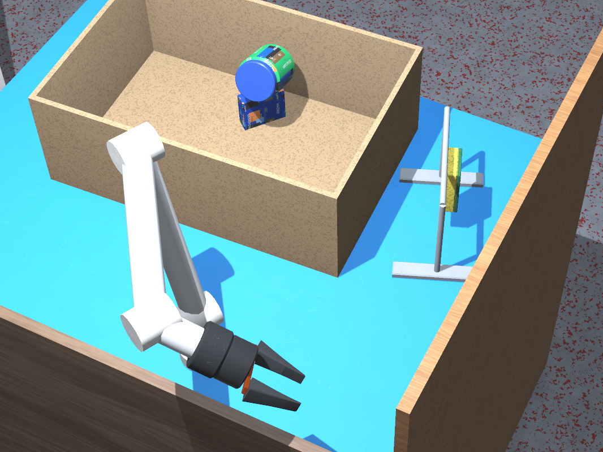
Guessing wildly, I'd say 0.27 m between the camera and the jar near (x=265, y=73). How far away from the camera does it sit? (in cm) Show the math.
Real size ≈ 12.2 cm
Endpoints: (241, 94), (287, 52)
Size in pixels = √((287 − 241)² + (94 − 52)²) = 62 px
Focal length ≈ 1250 px
Depth = focal length × real size ÷ size in pixels = 1250 × 12.2 ÷ 62 = 246.0 cm
